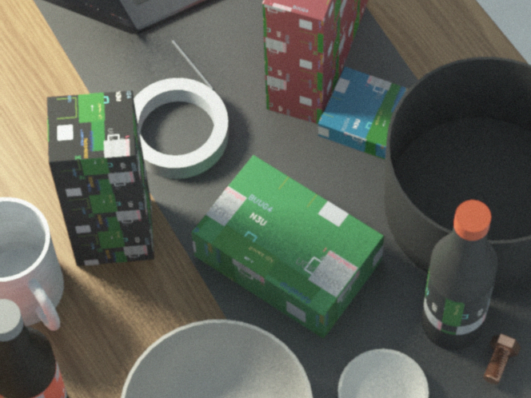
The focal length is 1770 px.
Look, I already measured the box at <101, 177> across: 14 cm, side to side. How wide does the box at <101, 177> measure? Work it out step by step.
Physical size ≈ 14.0 cm (from the question)
Answer: 14.0 cm
